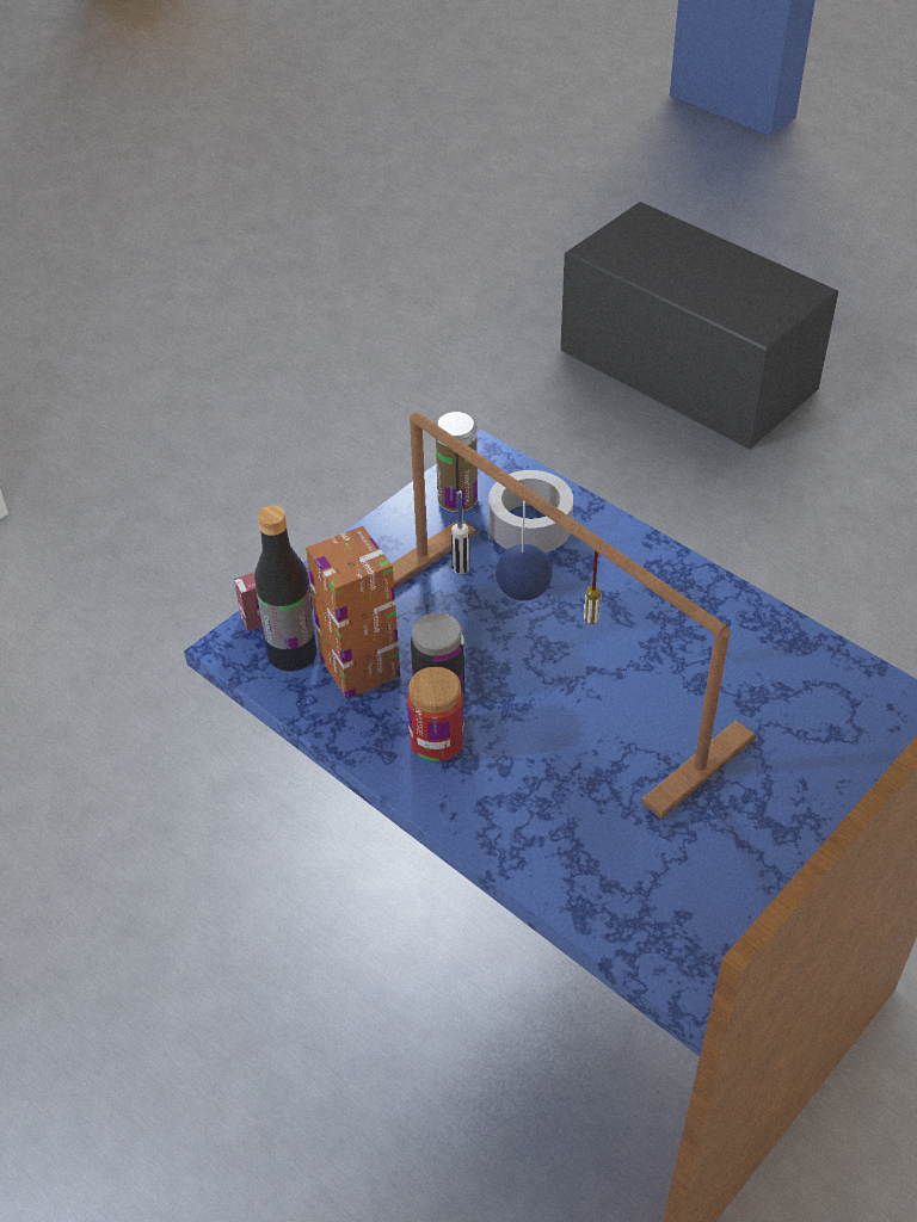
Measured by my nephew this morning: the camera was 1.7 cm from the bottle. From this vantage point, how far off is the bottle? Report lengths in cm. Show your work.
1.7 cm can't be right, so I'll go by the picture.
Physical span ≈ 5.7 cm
Endpoints: (257, 591), (307, 584)
Span in pixels = √((307 - 257)² + (591 - 584)²) = 50 px
Focal length ≈ 1490 px
Distance from the camera = focal length · physical span / span in pixels = 1490 · 5.7 / 50 = 169.9 cm
